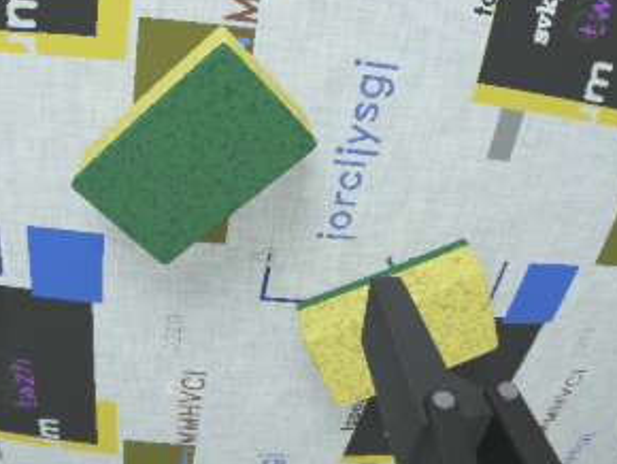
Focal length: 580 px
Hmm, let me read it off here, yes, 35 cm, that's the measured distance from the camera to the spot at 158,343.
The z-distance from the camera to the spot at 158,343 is 35 cm.
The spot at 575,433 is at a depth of 49 cm.
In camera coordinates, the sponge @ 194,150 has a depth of 24 cm.
